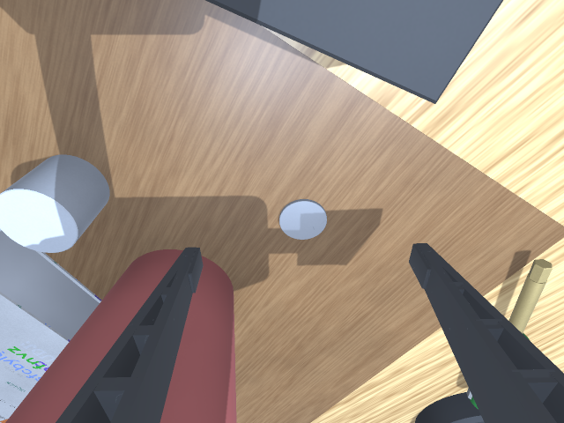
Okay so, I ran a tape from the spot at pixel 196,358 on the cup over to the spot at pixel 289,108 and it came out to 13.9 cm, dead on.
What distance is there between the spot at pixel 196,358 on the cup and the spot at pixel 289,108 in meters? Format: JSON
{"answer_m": 0.139}
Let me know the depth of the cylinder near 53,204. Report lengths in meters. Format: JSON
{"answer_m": 0.165}
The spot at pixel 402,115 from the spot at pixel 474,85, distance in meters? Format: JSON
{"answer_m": 0.038}
